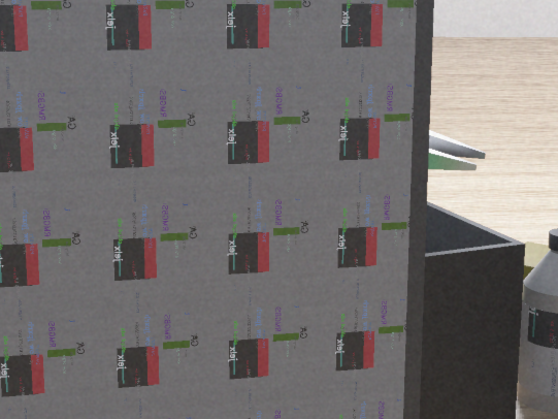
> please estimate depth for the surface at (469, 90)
276.8cm
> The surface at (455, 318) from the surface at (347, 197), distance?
30.5cm
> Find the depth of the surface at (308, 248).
58.7cm
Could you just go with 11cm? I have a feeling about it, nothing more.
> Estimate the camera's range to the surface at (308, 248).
58.7cm
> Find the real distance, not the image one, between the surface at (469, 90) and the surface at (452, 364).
196.3cm
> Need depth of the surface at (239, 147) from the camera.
56.8cm
